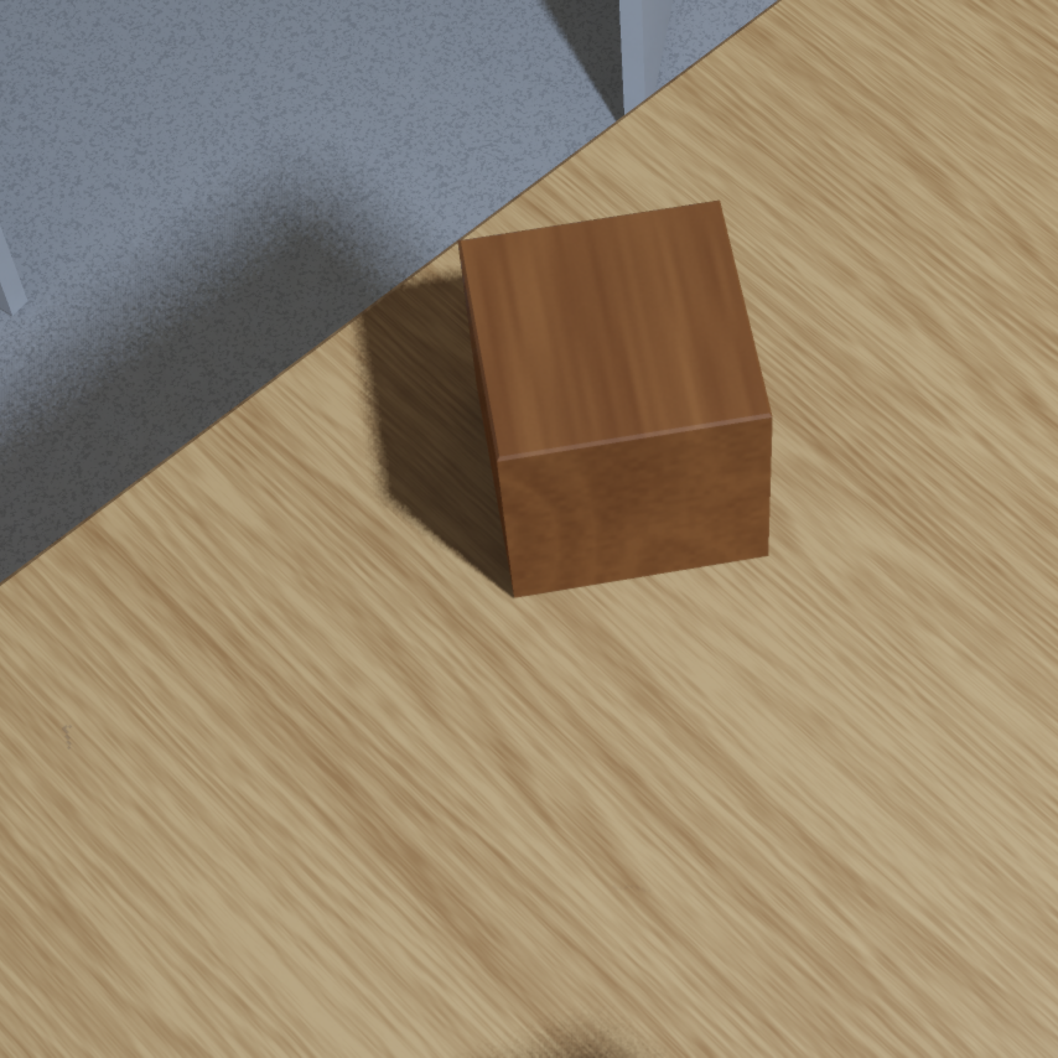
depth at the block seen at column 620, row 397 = 54cm
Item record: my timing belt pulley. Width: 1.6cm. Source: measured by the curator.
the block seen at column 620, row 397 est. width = 6cm
